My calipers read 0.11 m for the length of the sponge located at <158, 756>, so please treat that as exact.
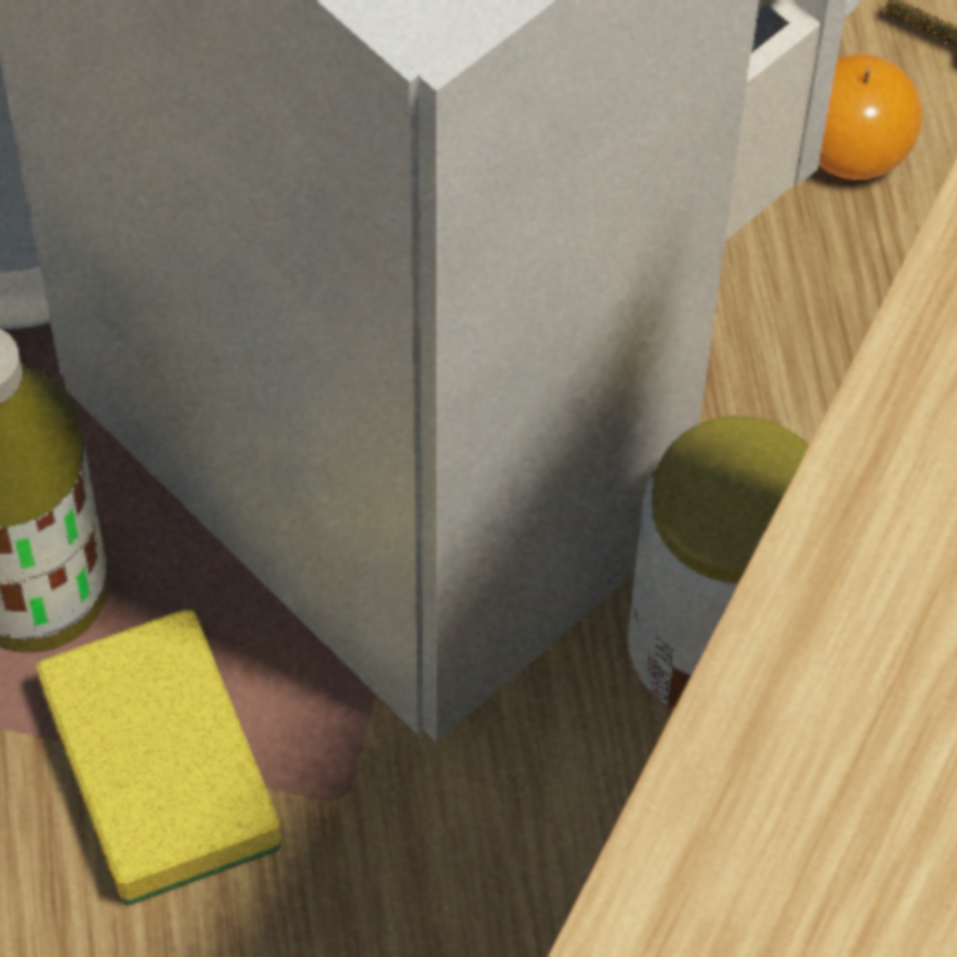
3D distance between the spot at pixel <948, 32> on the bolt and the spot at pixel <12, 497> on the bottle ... 0.53 m
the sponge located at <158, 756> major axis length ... 0.11 m
